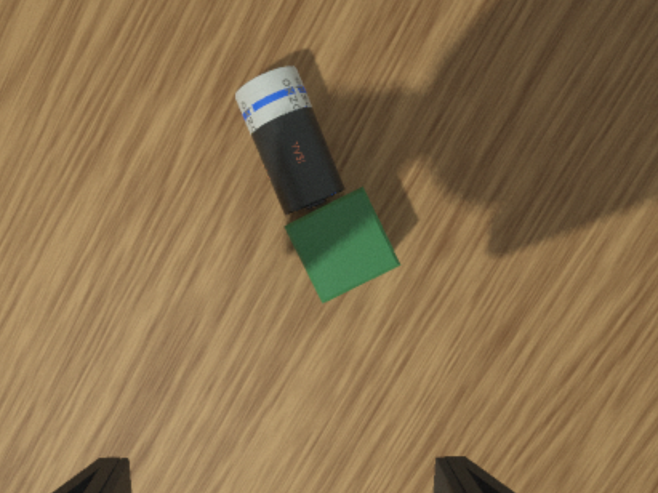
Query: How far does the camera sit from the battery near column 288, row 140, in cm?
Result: ~19.1 cm
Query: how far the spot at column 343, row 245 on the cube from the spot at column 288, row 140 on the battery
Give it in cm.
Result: ~4.4 cm
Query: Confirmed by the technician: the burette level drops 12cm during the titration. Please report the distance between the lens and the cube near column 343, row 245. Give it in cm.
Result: ~18.8 cm
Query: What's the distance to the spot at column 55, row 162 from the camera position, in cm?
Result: ~21 cm
